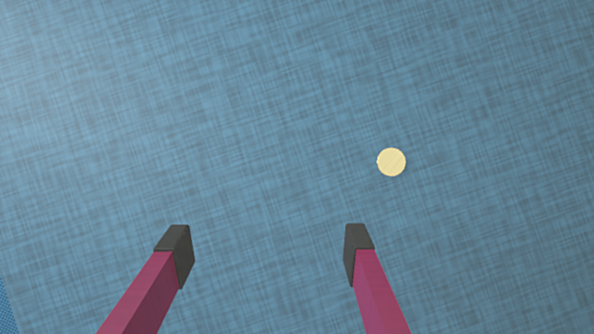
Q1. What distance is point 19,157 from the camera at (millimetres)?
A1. 202

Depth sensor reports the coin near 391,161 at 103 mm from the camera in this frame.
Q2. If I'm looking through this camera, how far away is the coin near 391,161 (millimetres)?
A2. 103

